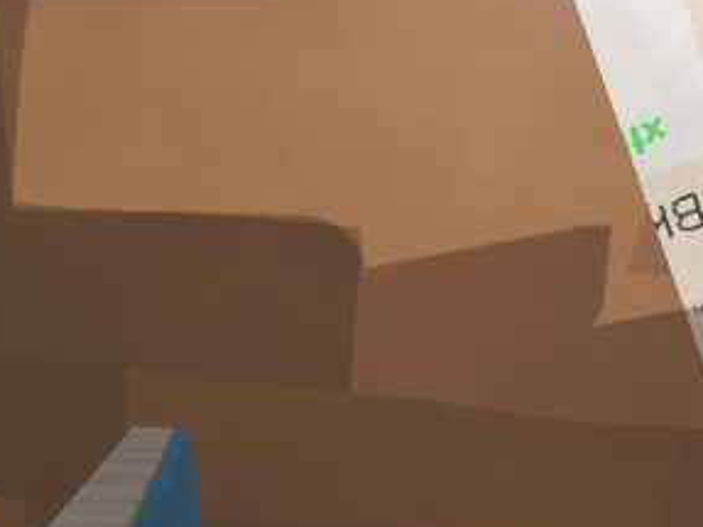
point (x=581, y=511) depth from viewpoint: 0.197 m
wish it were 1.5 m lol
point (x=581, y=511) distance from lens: 0.197 m
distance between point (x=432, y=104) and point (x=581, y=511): 0.104 m
